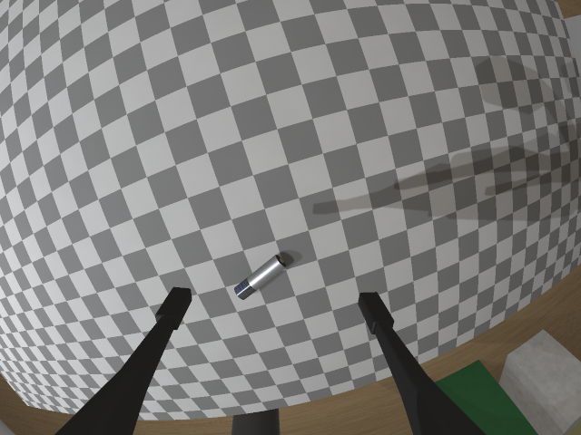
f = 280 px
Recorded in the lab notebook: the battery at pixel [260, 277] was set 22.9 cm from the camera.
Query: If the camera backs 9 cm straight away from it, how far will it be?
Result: 31.9 cm
